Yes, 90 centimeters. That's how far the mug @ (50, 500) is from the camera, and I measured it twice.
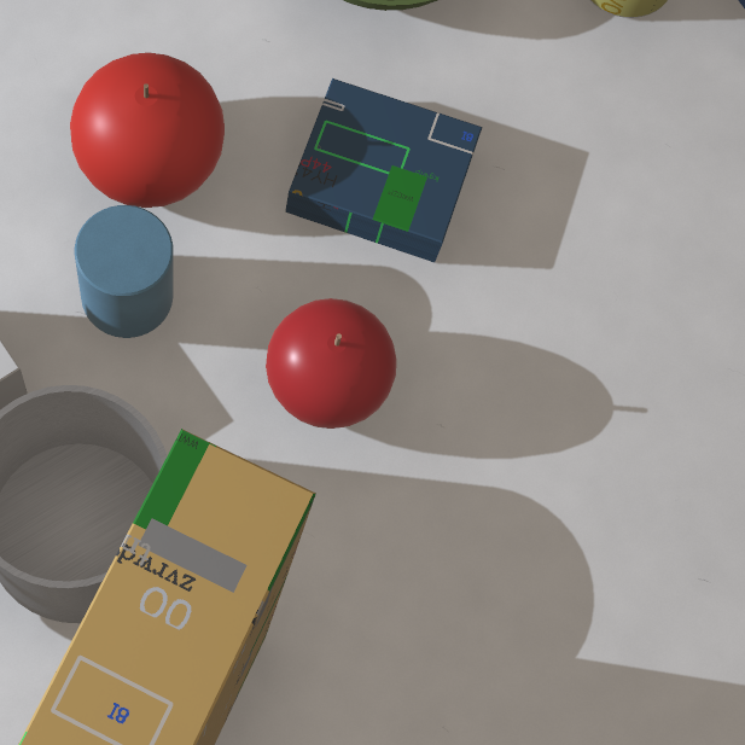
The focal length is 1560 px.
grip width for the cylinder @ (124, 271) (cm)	5.3
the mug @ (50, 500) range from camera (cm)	90
